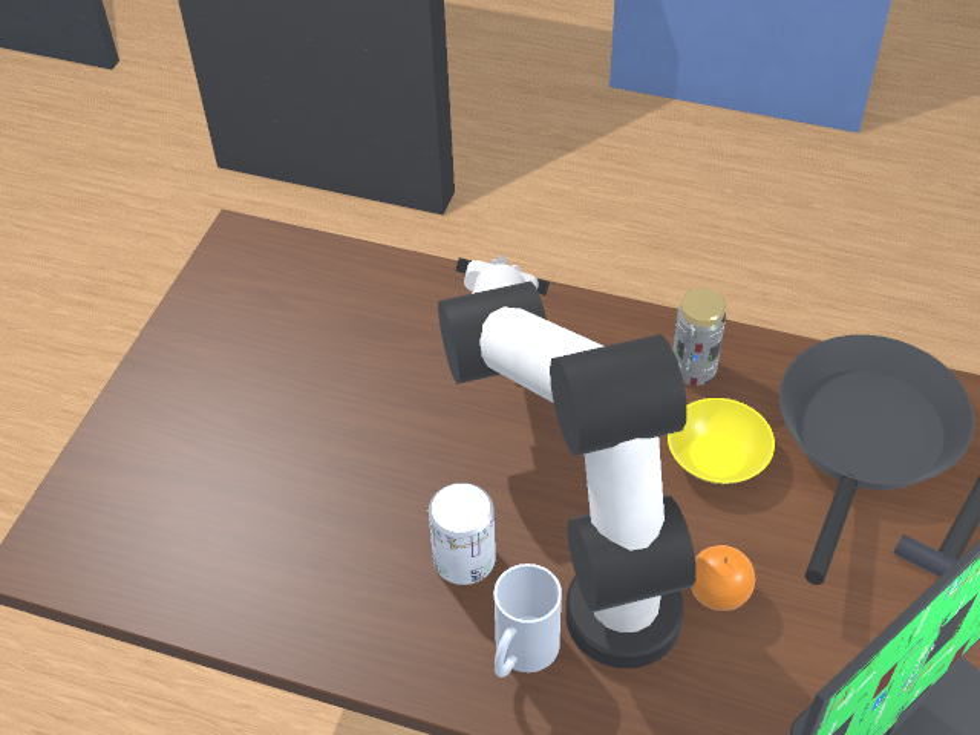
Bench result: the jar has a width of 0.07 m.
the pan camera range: 2.05 m.
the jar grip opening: 0.07 m.
